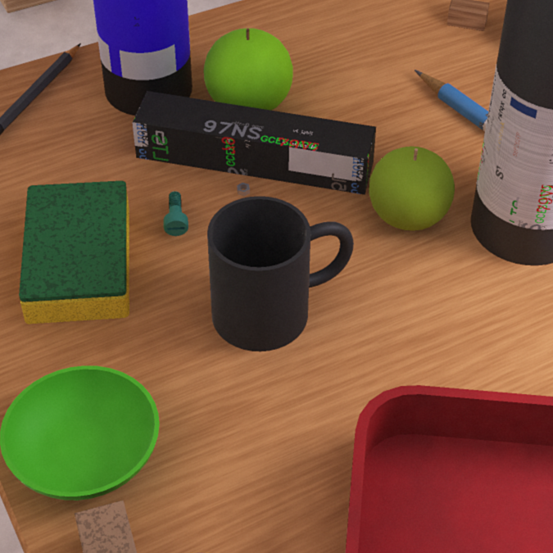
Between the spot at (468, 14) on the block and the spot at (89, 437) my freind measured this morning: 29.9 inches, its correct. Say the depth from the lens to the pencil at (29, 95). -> About 57.4 inches.
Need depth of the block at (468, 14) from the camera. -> About 61.2 inches.
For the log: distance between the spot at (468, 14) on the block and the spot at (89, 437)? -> 29.9 inches.
